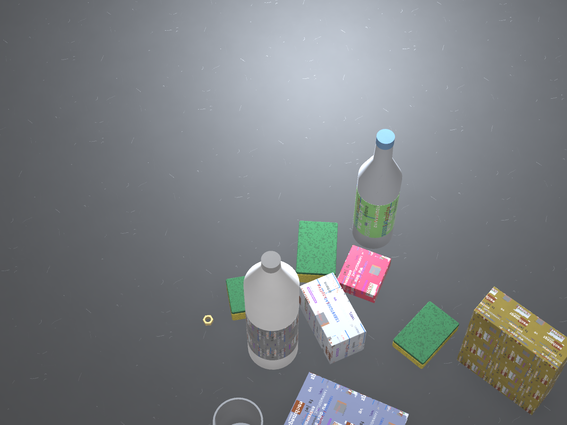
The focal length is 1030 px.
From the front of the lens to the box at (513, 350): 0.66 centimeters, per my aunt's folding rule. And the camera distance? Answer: That 0.66 centimeters doesn't fit this picture. I'd estimate 163 centimeters.
